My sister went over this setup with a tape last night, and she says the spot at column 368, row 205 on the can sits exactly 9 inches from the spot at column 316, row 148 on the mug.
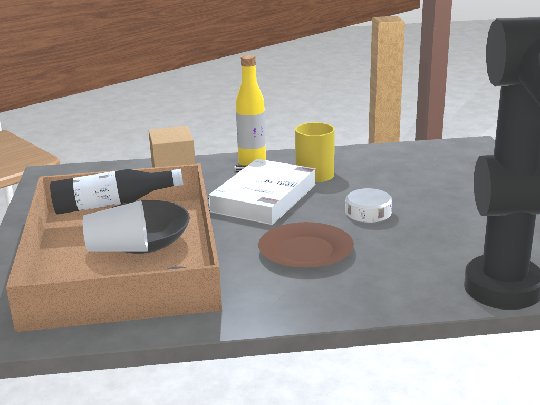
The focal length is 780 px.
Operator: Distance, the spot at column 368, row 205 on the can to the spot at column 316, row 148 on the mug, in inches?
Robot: 9 inches
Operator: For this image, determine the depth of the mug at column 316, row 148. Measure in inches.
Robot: 66 inches
